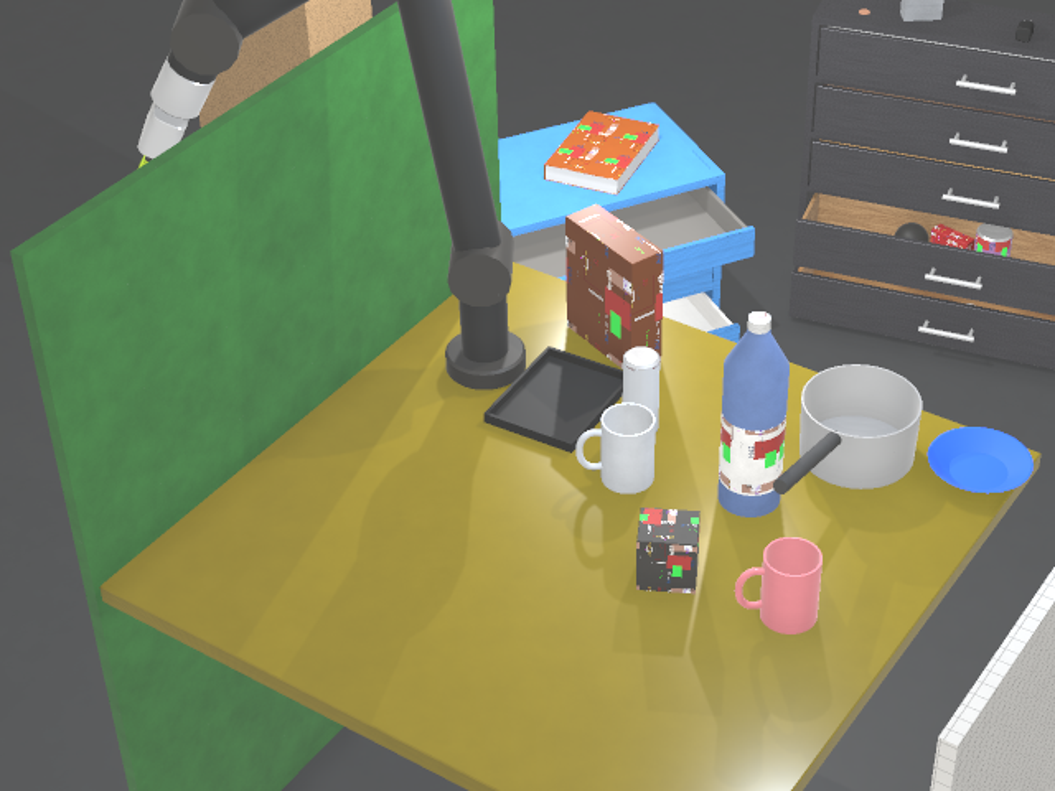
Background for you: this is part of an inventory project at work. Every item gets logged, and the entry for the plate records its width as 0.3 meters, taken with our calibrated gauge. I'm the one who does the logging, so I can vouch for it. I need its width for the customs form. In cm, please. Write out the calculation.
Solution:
True span = 30.0 cm, as given
There's nothing to calculate: the width is 30.0 cm.
